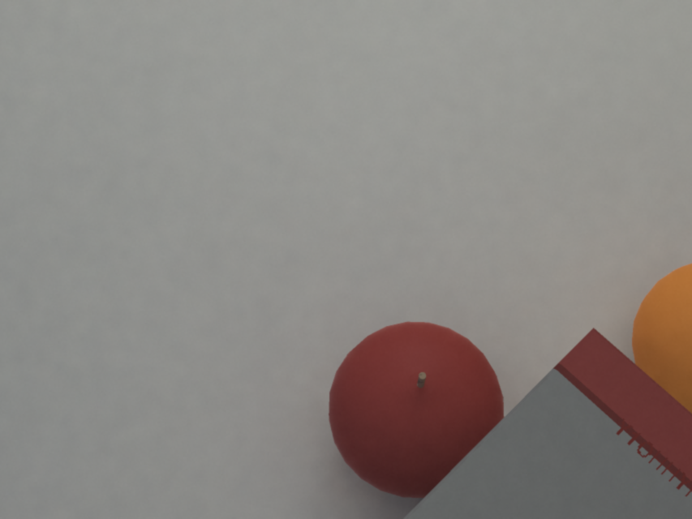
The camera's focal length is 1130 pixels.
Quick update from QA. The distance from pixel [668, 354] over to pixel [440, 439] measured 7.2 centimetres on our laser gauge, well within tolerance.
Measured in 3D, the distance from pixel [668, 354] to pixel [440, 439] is 7.2 centimetres.
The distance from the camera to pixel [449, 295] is 36.8 centimetres.
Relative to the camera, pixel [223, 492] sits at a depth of 34.2 centimetres.
